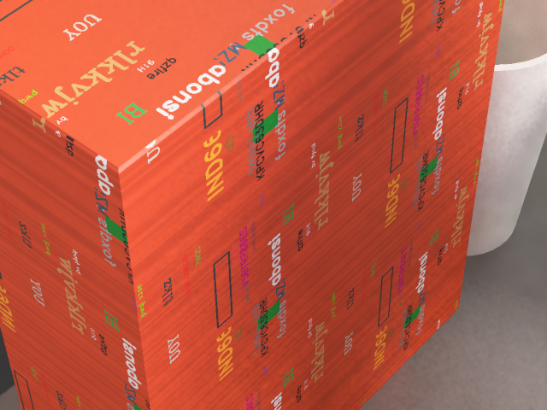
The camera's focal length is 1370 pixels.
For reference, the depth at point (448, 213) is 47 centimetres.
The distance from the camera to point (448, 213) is 47 centimetres.
